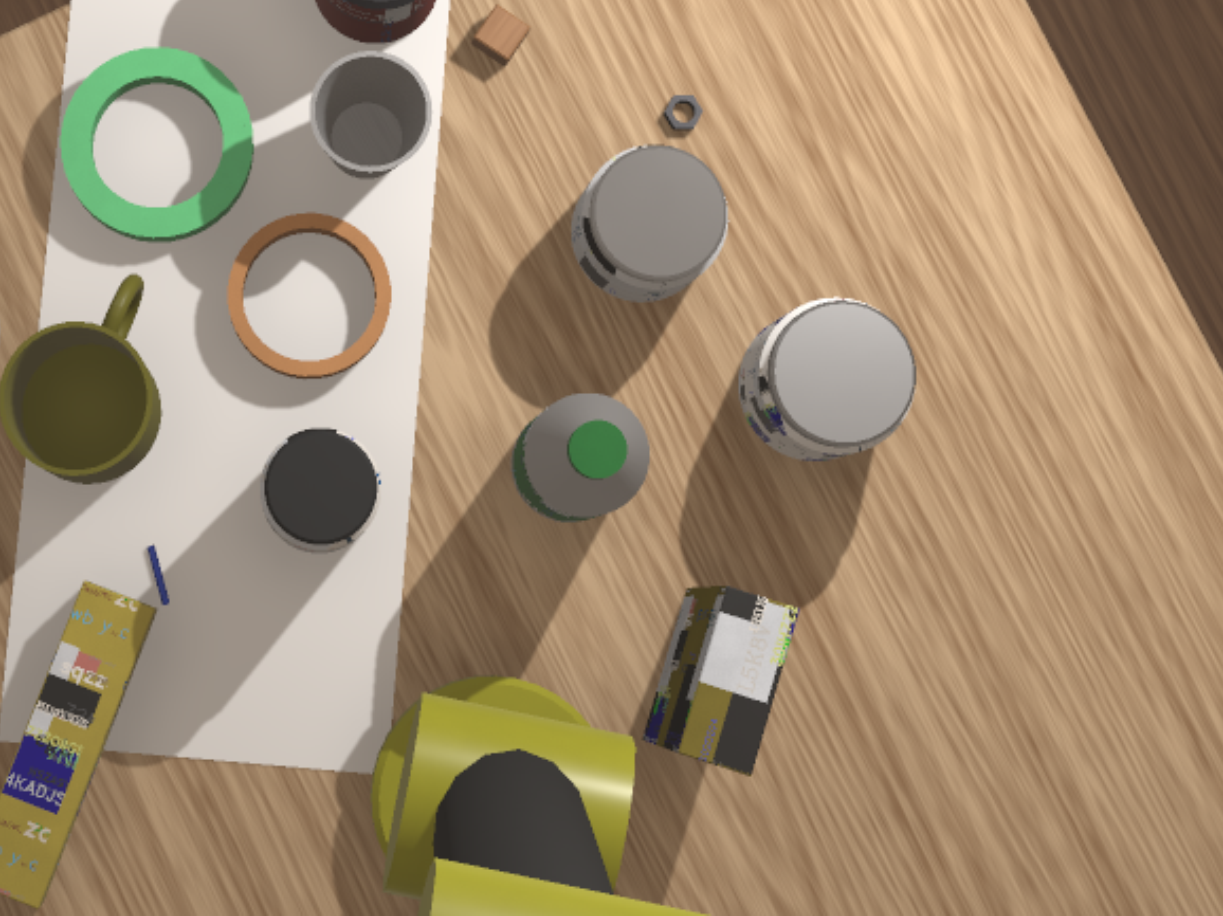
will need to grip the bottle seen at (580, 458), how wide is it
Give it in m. around 0.07 m
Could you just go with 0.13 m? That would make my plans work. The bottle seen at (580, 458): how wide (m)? around 0.07 m
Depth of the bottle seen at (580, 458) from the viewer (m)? around 1.56 m
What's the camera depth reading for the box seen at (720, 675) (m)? around 1.56 m
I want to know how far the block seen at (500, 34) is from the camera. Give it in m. around 1.75 m
